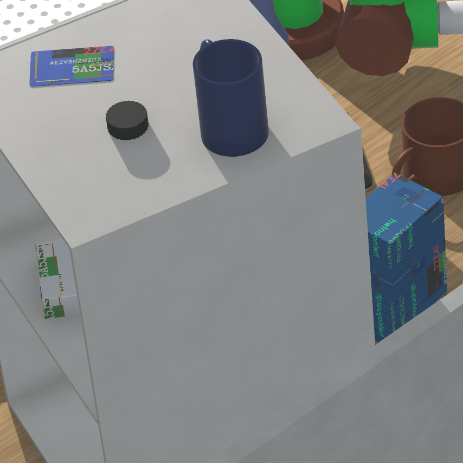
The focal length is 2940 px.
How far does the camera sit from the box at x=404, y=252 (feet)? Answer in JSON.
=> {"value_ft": 10.8}
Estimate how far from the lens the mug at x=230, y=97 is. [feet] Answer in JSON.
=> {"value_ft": 9.3}
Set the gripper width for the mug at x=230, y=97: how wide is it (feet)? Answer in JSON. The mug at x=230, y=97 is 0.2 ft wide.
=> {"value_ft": 0.2}
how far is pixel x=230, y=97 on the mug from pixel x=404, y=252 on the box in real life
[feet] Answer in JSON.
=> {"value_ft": 1.6}
